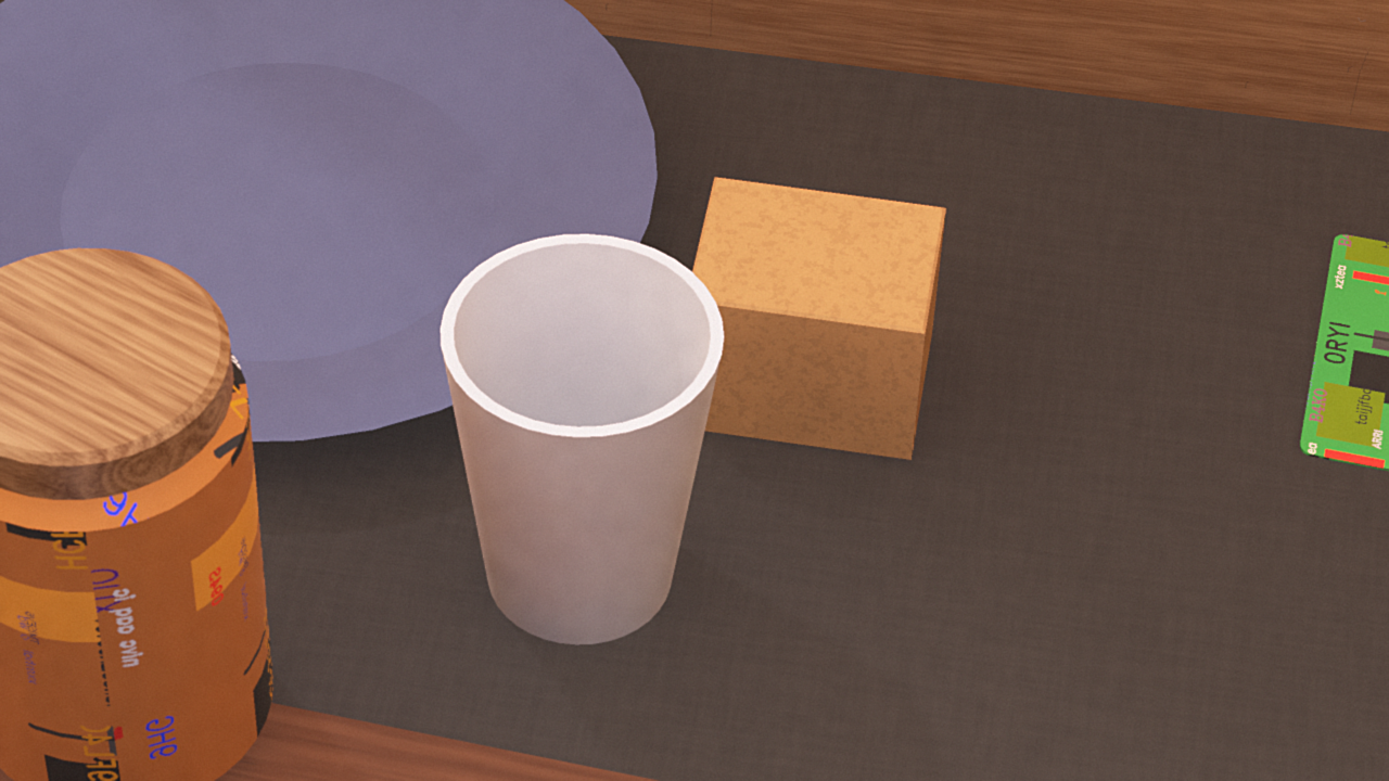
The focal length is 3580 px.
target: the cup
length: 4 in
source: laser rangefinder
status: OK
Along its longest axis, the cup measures 4 in.
